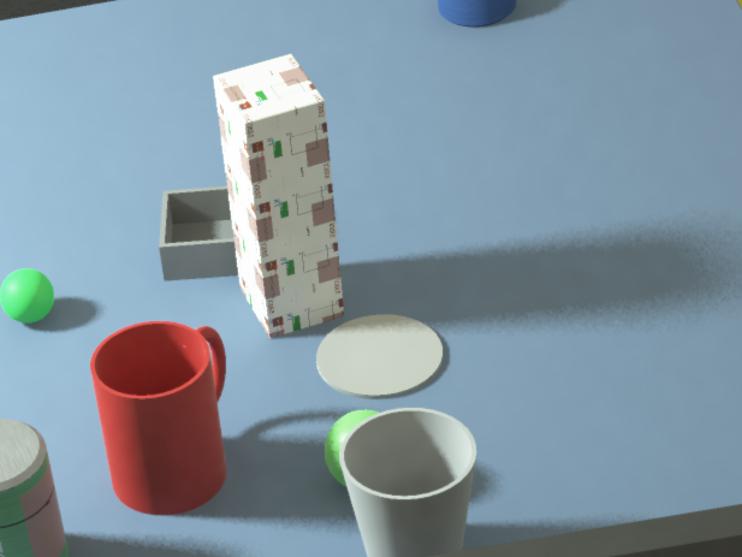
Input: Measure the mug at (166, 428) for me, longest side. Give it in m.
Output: Around 0.14 meters
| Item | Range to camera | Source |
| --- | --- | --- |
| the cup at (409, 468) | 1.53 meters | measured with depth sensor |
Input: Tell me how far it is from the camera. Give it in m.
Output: 1.53 meters
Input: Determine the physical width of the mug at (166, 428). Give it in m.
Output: Around 0.08 meters
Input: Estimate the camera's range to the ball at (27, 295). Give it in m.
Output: Around 1.76 meters
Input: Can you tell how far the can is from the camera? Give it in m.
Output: Around 1.5 meters
